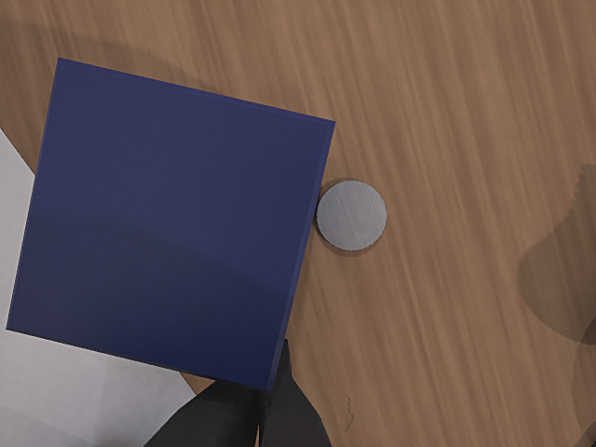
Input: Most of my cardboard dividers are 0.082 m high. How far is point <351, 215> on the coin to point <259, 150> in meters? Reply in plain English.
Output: The straight-line distance between point <351, 215> on the coin and point <259, 150> is 0.06 m.
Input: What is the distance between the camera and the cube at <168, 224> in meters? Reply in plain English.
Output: In camera coordinates, the cube at <168, 224> has a depth of 0.086 m.
